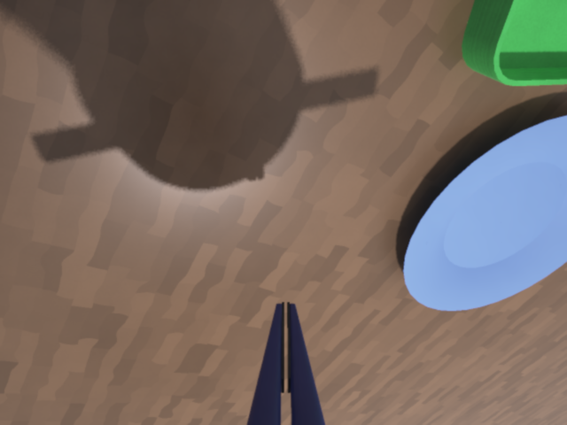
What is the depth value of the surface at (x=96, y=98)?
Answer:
133 mm
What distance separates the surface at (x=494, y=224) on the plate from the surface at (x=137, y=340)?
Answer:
235 mm
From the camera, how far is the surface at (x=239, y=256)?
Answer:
198 mm
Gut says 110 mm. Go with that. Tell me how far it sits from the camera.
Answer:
198 mm
